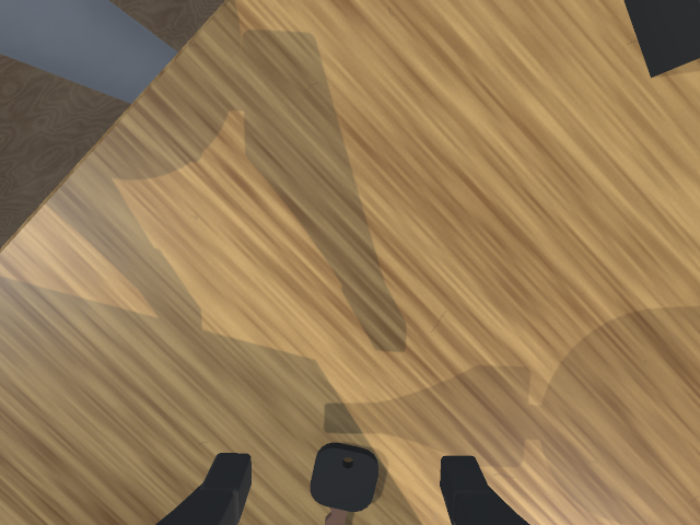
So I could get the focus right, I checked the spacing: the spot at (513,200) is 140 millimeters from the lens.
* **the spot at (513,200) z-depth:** 140 millimeters.
